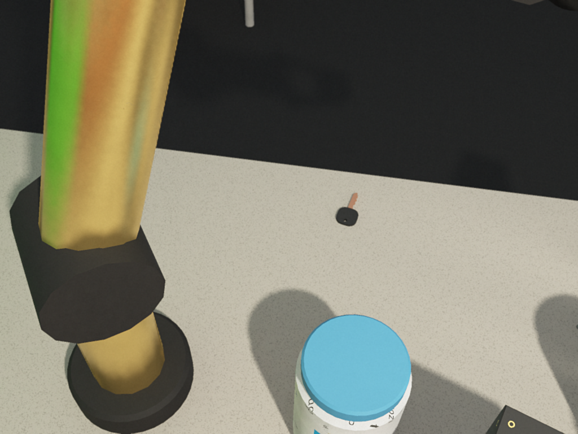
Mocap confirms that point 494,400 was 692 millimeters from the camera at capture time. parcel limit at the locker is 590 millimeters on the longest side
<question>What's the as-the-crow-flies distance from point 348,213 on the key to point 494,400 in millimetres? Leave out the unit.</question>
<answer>291</answer>
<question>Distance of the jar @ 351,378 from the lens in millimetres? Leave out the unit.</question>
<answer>539</answer>
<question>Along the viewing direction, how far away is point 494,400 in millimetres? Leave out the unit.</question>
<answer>692</answer>
